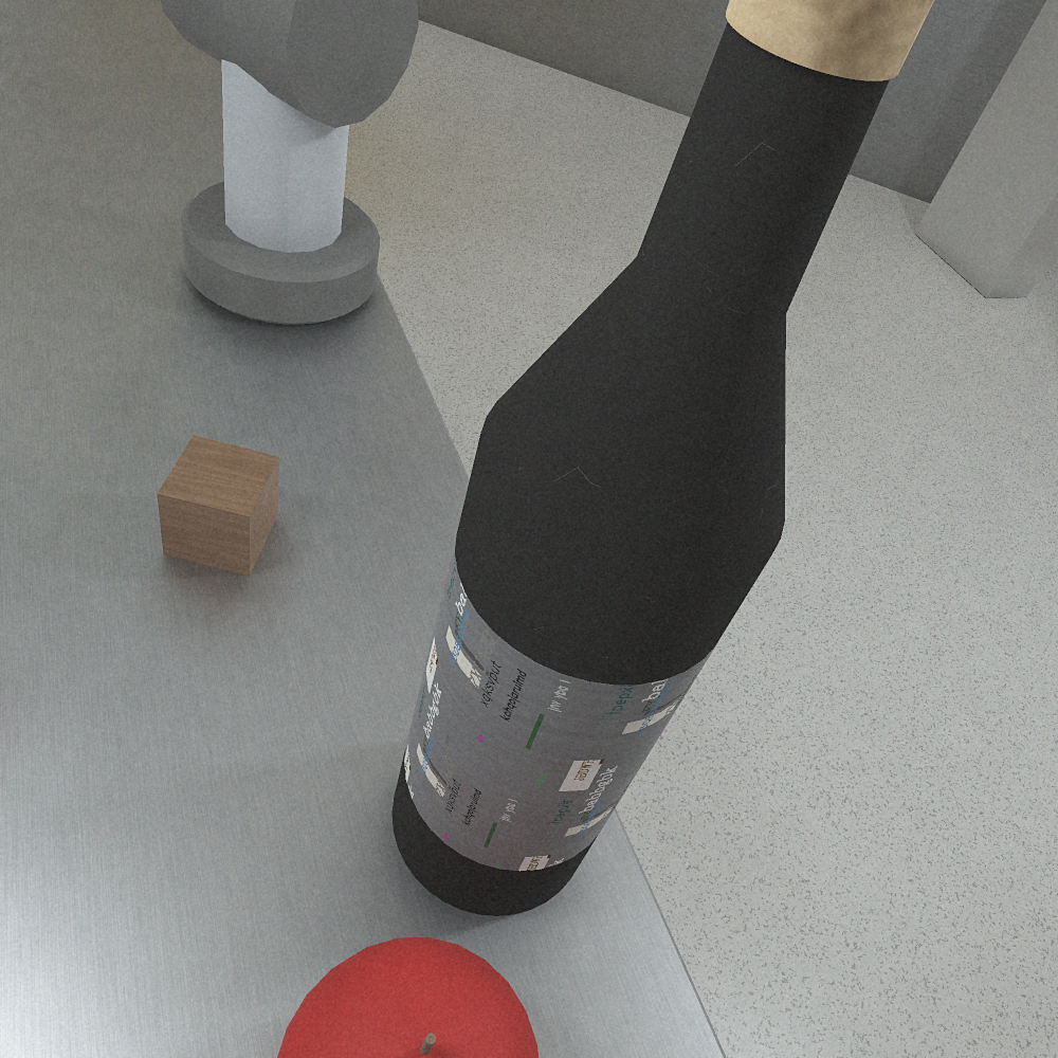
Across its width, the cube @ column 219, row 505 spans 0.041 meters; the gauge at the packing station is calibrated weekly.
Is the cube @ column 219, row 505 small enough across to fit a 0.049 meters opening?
Yes.
